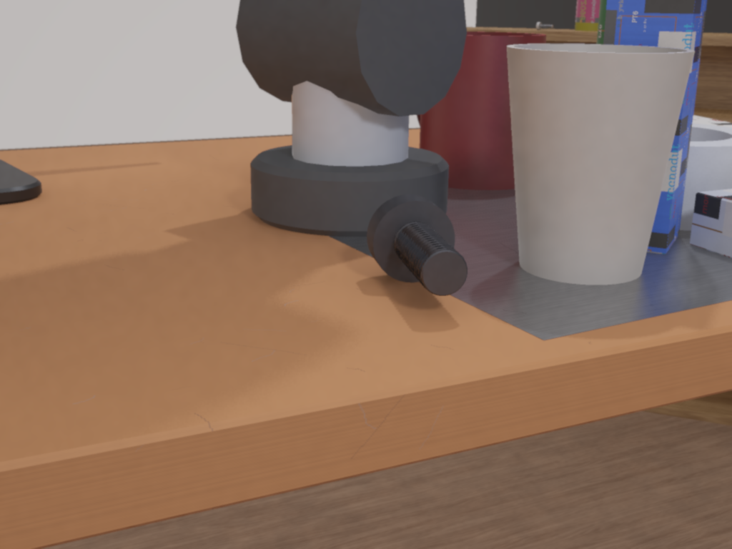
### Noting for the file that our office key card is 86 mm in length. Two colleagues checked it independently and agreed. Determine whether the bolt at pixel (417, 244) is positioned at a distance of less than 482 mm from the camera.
Yes.

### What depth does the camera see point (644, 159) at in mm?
~394 mm.

